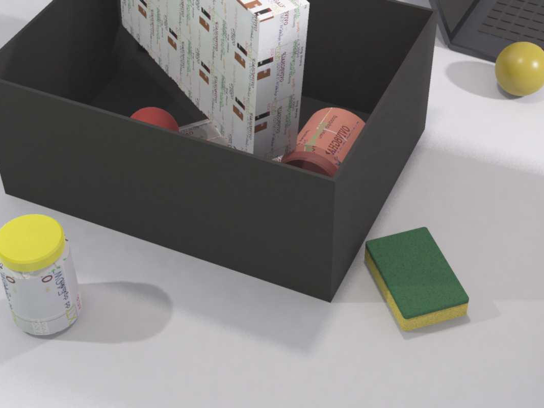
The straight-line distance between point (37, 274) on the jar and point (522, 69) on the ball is 63.3 centimetres.
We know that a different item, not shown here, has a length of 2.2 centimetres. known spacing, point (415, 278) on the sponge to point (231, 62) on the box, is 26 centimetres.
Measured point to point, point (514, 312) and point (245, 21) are 36.3 centimetres apart.
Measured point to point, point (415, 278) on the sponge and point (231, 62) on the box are 26 centimetres apart.
